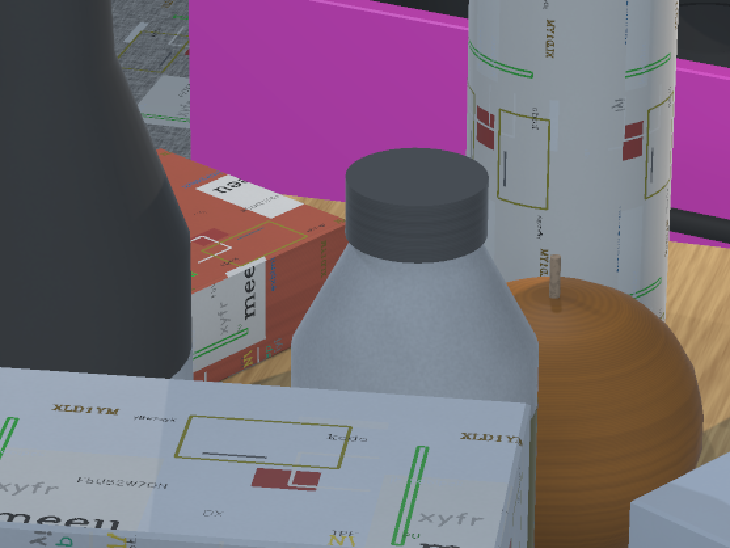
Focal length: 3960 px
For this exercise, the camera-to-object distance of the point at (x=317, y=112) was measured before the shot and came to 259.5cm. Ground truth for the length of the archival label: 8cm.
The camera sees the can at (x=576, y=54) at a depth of 134cm.
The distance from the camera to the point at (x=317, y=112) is 259.5cm.
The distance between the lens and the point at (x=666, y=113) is 137.1cm.
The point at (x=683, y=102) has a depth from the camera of 246.7cm.
